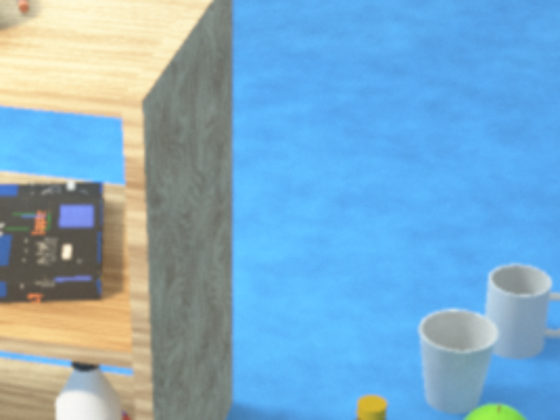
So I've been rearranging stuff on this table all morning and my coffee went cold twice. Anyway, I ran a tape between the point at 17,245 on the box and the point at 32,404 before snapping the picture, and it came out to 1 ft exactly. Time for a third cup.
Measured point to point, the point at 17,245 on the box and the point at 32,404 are 1 ft apart.
